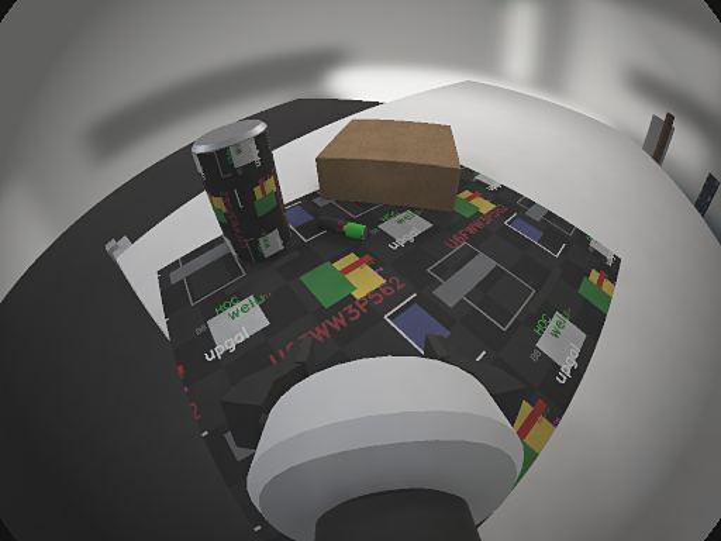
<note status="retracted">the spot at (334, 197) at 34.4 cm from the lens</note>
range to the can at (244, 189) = 19.2 cm.
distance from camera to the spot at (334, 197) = 31.6 cm.
